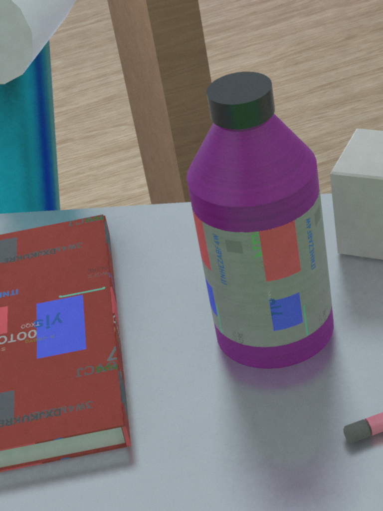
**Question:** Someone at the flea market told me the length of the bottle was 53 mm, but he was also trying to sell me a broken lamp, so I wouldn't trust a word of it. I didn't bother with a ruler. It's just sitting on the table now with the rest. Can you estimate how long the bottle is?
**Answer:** Somewhere around 152 mm.

